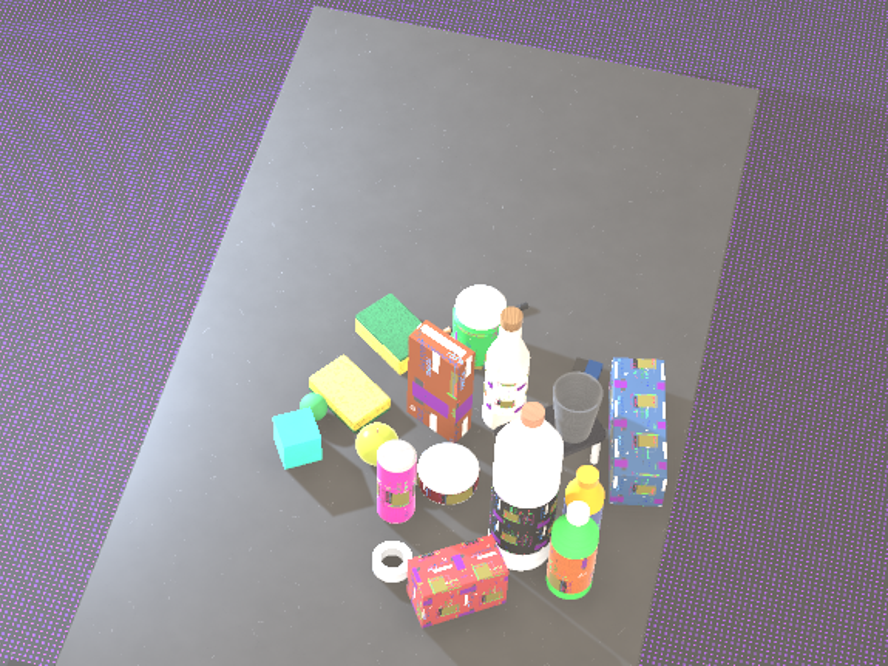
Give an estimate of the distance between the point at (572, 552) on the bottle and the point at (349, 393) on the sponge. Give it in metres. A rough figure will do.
~0.4 m.
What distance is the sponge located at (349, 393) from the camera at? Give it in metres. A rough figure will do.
~3.2 m.
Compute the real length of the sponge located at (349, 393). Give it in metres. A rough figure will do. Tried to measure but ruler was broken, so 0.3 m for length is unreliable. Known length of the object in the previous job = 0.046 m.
~0.1 m.
